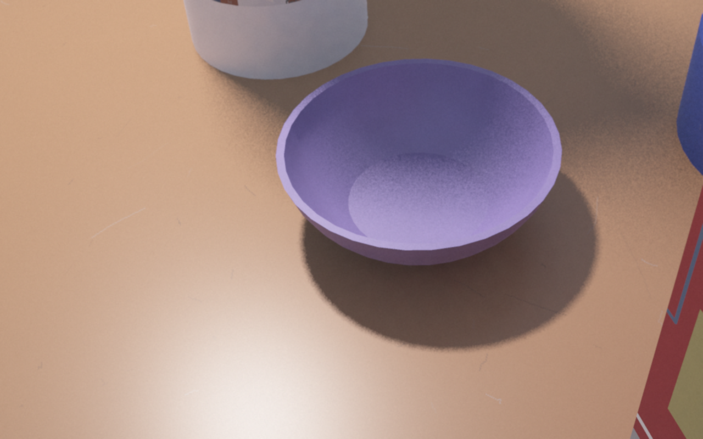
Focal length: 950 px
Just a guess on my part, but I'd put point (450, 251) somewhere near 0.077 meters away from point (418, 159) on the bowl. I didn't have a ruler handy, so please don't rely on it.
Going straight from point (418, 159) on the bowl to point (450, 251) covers 0.079 meters.
